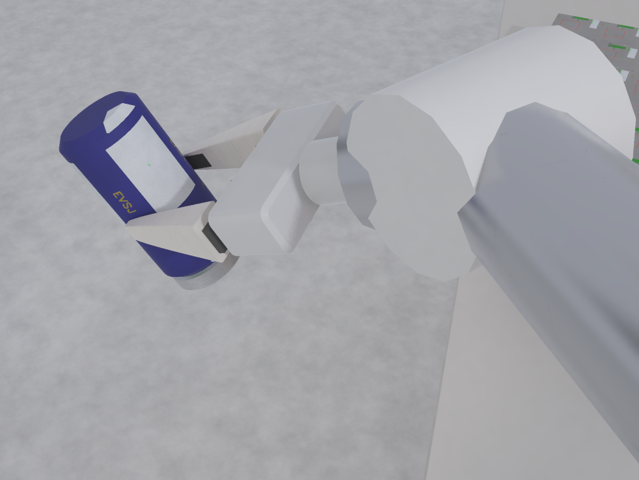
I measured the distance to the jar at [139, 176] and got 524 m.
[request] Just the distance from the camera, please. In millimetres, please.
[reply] Roughly 524 millimeters. The 524 m figure must have the wrong number or unit.
